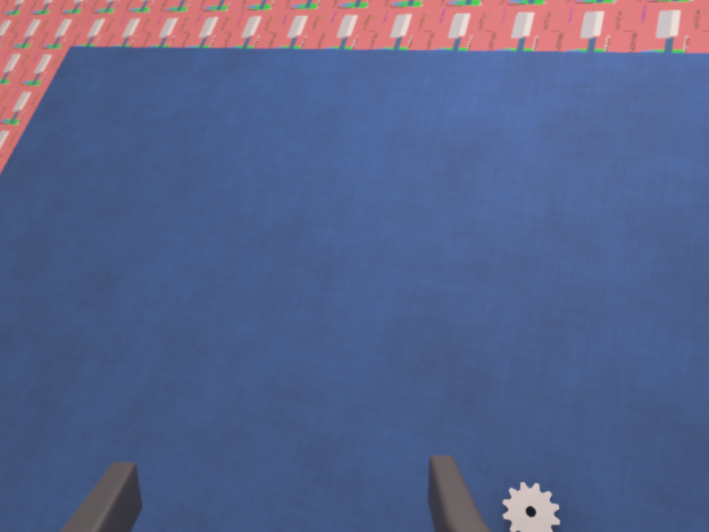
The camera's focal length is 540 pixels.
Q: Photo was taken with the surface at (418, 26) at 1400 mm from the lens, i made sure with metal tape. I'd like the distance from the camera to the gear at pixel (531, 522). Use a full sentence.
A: The gear at pixel (531, 522) is at a depth of 350 mm.
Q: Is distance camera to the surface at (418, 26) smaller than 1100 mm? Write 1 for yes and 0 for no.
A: 0
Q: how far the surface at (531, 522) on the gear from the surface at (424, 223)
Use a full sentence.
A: From the surface at (531, 522) on the gear to the surface at (424, 223) it is 242 mm.
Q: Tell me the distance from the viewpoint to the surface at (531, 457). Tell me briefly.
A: The scene depth at the surface at (531, 457) is 379 mm.
